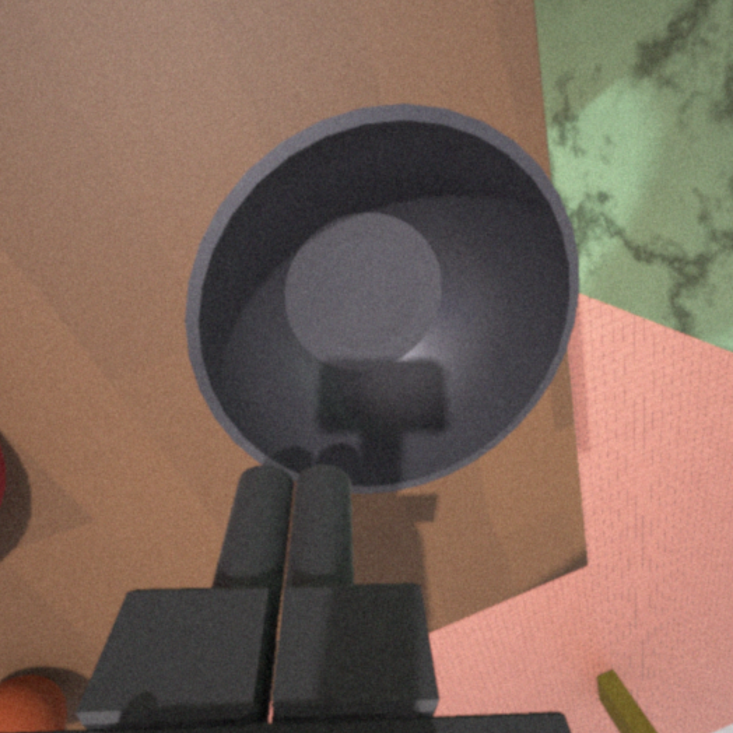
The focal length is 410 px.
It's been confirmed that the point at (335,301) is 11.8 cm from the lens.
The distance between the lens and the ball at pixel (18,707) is 14 cm.
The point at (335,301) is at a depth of 11.8 cm.
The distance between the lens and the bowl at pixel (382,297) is 12.1 cm.
